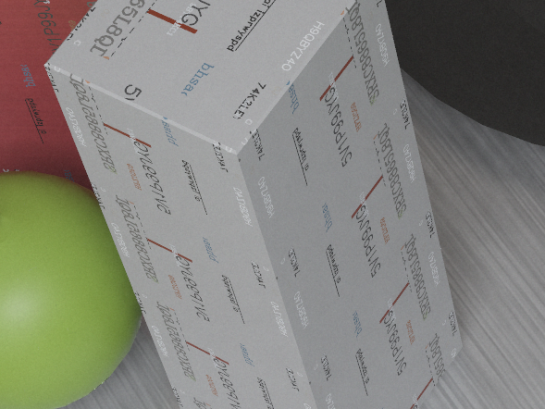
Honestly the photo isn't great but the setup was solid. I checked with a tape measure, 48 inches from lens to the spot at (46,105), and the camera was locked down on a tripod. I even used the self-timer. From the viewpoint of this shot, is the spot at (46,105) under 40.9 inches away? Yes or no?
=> no
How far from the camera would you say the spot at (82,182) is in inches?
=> roughly 49.9 inches
